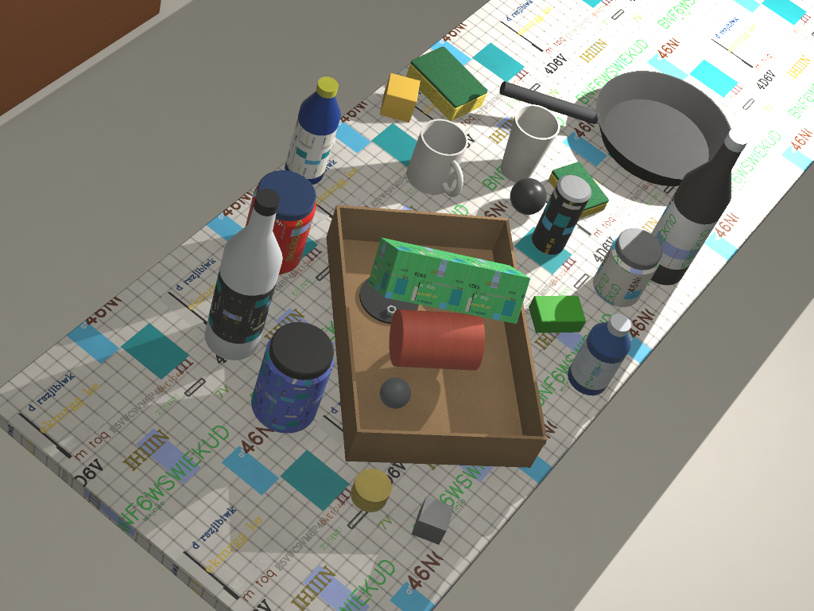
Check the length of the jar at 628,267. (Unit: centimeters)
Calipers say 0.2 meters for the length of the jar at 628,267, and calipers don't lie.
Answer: 20
